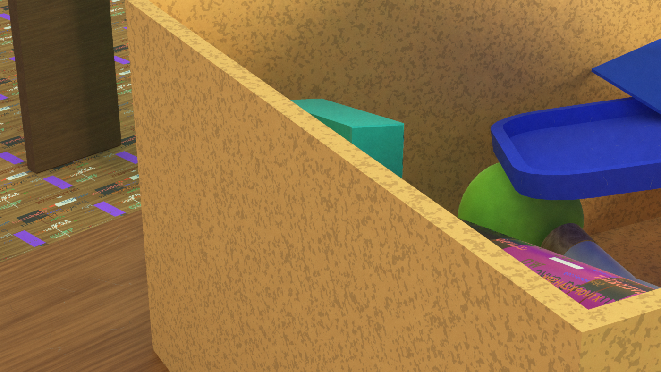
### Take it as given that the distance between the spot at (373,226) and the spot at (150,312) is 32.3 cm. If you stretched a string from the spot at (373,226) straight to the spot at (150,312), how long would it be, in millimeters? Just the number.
323

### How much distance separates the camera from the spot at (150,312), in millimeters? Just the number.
790

